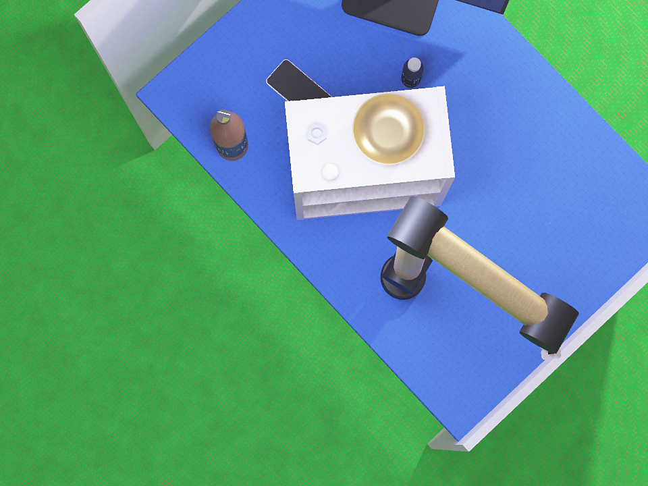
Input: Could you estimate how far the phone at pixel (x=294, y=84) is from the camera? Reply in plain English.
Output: It's 333 centimetres away.
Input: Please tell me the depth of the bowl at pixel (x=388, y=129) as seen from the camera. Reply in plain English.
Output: About 295 centimetres from the camera.
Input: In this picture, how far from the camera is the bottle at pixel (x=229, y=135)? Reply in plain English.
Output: Somewhere near 310 centimetres.
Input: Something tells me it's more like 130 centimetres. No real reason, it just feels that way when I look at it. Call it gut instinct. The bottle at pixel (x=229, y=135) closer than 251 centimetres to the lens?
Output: no
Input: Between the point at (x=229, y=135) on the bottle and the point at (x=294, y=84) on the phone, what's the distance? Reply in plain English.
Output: I'd say 30 centimetres.
